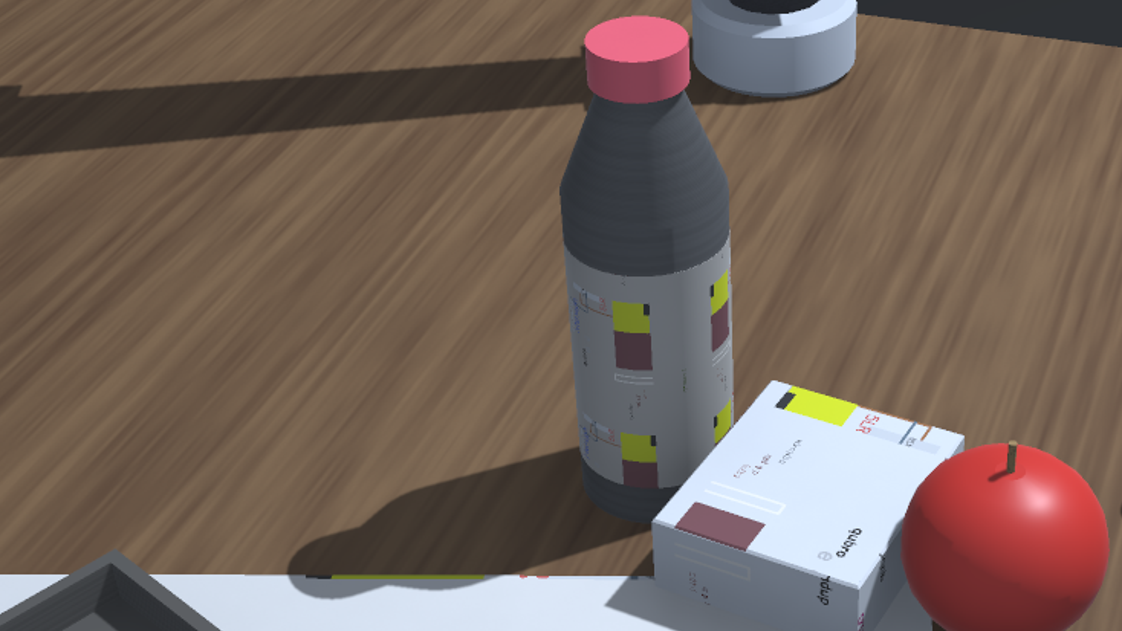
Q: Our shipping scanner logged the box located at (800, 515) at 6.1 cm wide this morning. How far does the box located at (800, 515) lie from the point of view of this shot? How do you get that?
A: True size = 6.1 cm (from the question)
Endpoints: (695, 471), (901, 542)
Apparent size = √((901 - 695)² + (542 - 471)²) = 218 px
Focal length ≈ 1940 px
Depth = focal length × true size / apparent size = 1940 × 6.1 / 218 = 54.3 cm
